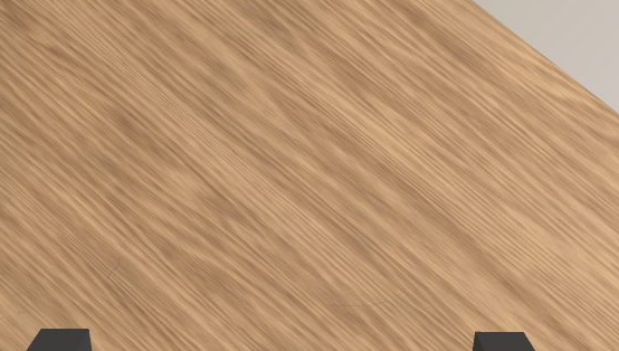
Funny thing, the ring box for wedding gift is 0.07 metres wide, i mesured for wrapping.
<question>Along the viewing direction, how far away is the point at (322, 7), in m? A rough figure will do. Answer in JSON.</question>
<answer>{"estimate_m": 0.29}</answer>
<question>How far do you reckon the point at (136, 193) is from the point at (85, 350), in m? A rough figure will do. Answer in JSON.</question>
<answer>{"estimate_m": 0.16}</answer>
